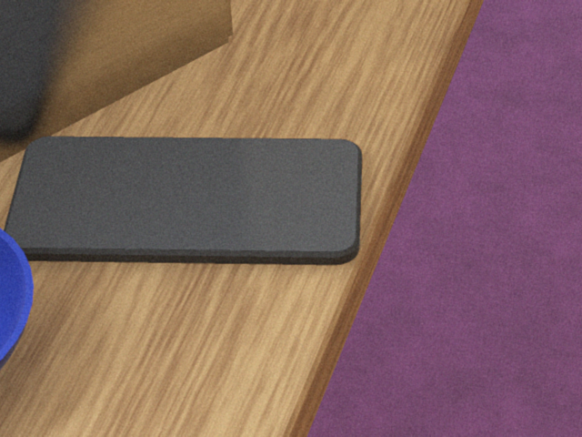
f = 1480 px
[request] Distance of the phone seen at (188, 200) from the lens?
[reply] 668 mm
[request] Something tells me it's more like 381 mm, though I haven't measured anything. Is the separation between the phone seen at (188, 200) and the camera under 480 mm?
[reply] nope
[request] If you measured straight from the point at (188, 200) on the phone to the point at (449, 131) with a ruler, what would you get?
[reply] 1240 mm
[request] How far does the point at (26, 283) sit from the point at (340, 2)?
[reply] 267 mm
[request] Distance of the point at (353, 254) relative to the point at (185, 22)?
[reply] 163 mm
